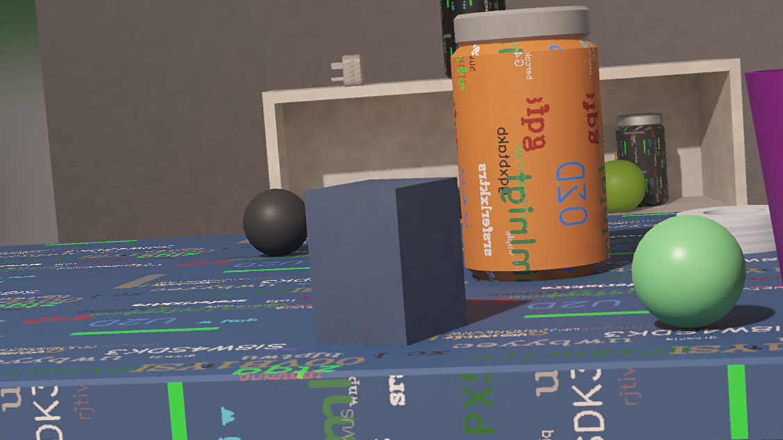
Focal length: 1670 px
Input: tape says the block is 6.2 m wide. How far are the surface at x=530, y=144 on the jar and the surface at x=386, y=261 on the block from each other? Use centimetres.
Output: 16.8 centimeters
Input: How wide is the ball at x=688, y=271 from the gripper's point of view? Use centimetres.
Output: 4.2 centimeters
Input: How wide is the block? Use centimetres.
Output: That 6.2 m doesn't fit this picture. I'd estimate 6.2 centimeters.
